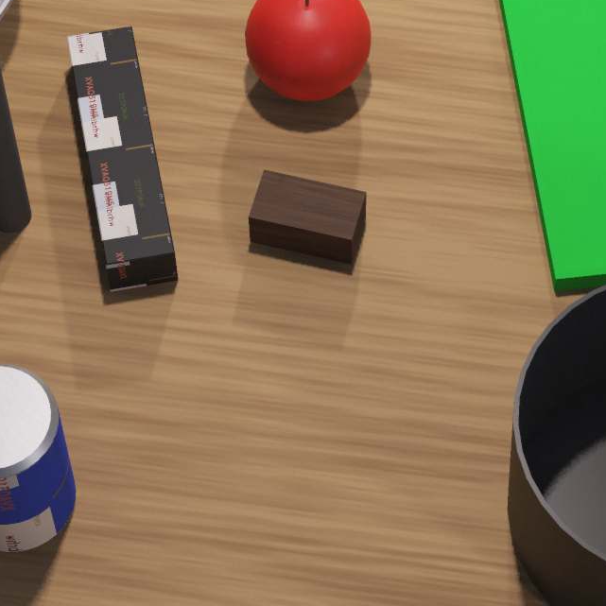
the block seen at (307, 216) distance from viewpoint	5.1 feet
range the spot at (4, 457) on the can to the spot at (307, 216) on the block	0.9 feet
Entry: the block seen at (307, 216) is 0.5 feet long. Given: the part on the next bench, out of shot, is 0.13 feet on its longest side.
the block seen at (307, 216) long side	0.5 feet
